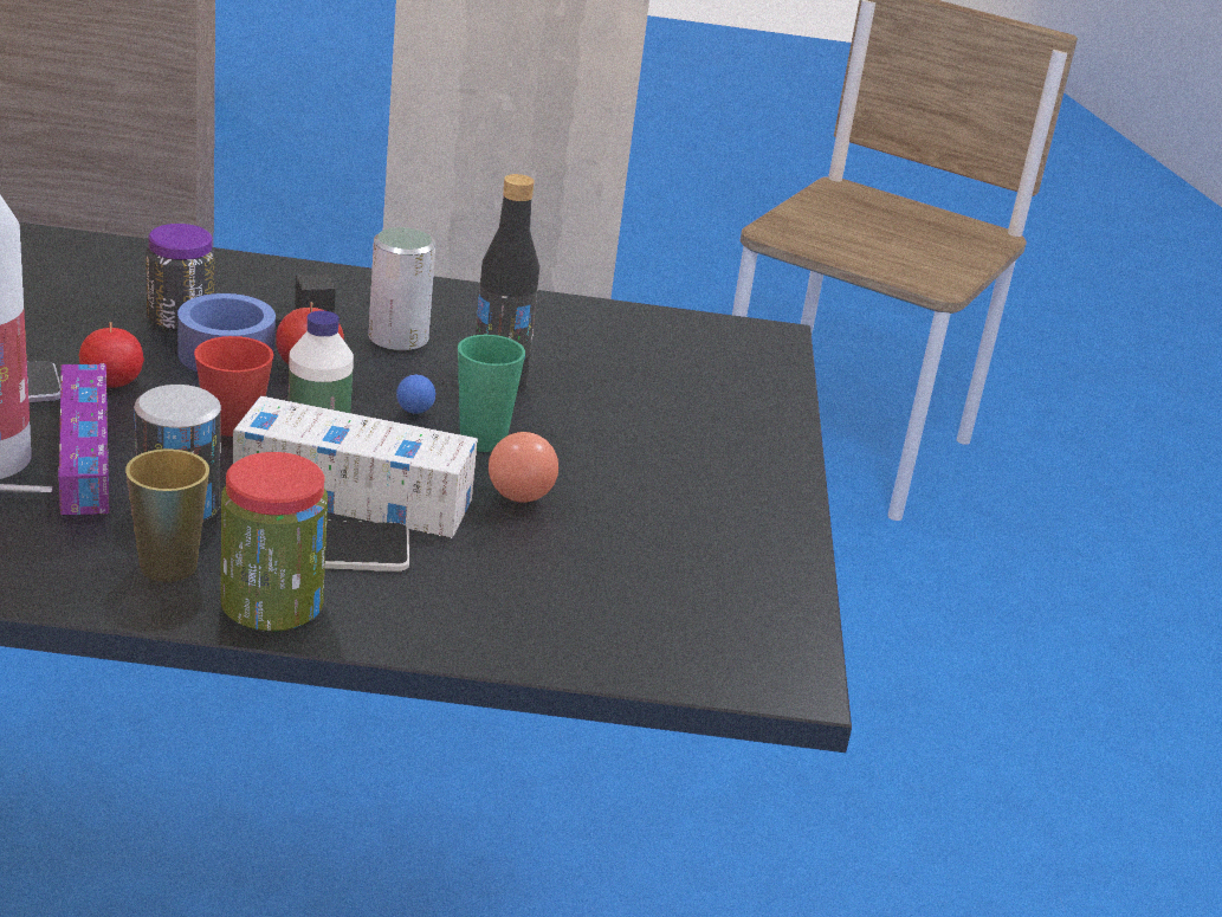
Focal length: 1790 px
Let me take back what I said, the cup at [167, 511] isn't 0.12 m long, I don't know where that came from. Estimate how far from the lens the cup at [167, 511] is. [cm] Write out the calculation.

Real span ~ 11.2 cm
Edge pixels: (167, 450), (167, 581)
Apparent span = 581 - 450 = 131 px
Distance from the camera = focal length * real span / apparent span = 1790 * 11.2 / 131 = 153.0 cm
